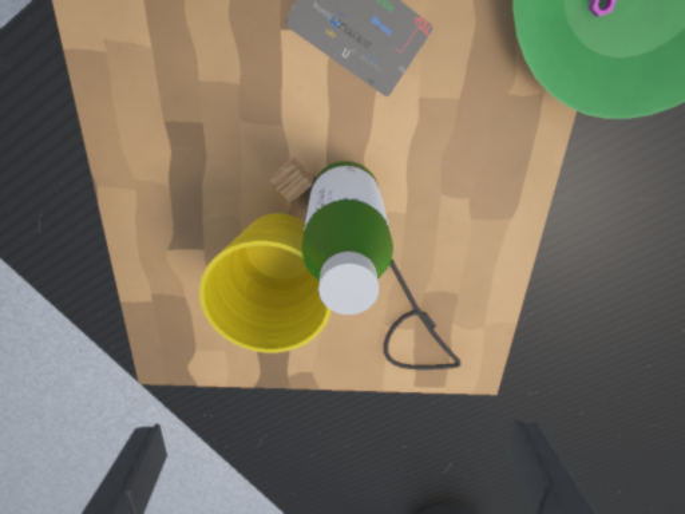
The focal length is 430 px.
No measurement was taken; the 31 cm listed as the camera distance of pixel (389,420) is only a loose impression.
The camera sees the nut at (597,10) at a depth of 27.9 cm.
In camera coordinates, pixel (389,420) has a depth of 46.5 cm.
